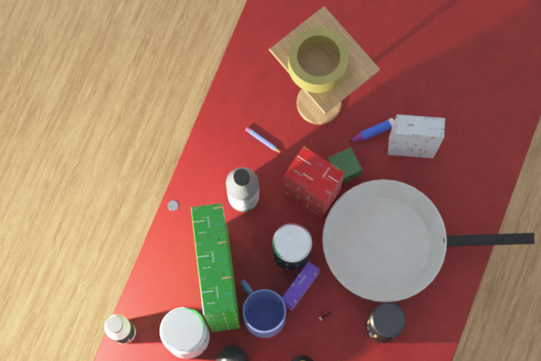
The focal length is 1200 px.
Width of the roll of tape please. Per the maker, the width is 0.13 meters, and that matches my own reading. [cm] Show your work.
Real size ≈ 13.0 cm (your figure)
No estimate is needed, so the answer is 13.0 cm.
